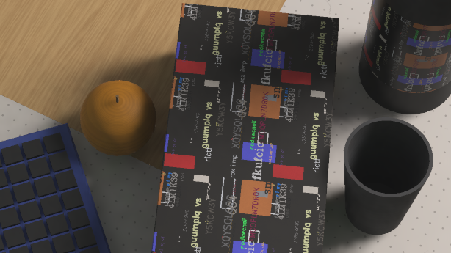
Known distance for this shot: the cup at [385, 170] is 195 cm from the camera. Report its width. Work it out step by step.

Depth = 195.0 cm, as given
Endpoints: (344, 176), (429, 176)
Apparent span = 429 - 344 = 85 px
Focal length ≈ 1760 px
Physical span = depth × apparent span / focal length = 195.0 × 85 / 1760 = 9.4 cm
